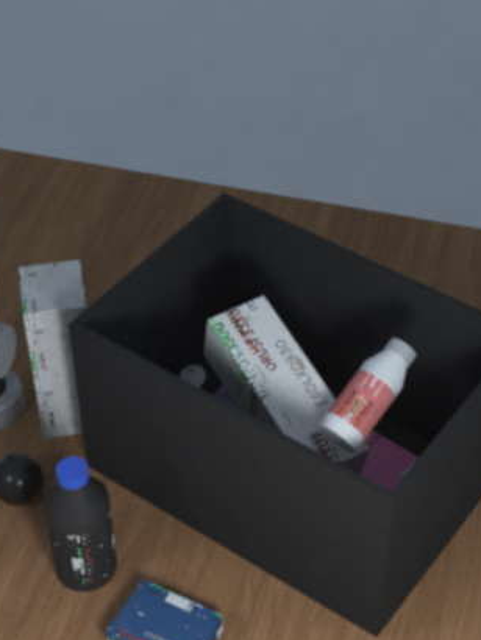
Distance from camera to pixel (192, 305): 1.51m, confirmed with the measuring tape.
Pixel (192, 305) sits 1.51m from the camera.
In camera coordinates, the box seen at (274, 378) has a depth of 1.33m.
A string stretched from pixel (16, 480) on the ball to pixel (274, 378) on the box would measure 0.3m.
